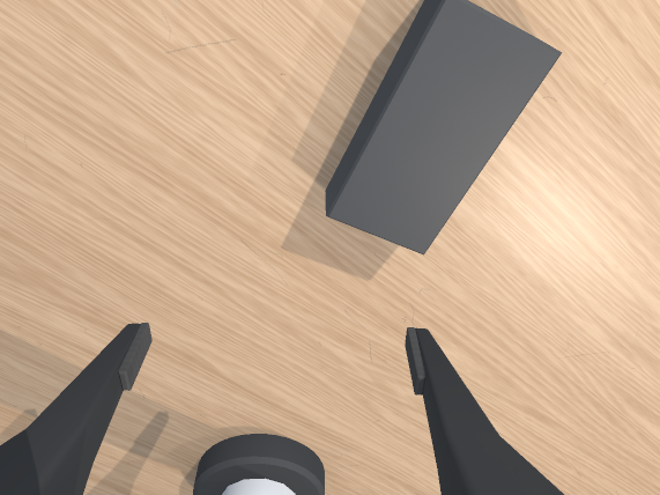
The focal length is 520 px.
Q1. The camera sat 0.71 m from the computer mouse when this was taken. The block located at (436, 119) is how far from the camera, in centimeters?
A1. 20.2 cm.

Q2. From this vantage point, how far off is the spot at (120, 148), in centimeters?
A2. 23.3 cm.

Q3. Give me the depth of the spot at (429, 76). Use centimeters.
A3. 19.3 cm.

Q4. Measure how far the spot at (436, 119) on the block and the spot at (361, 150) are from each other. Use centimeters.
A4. 3.2 cm.

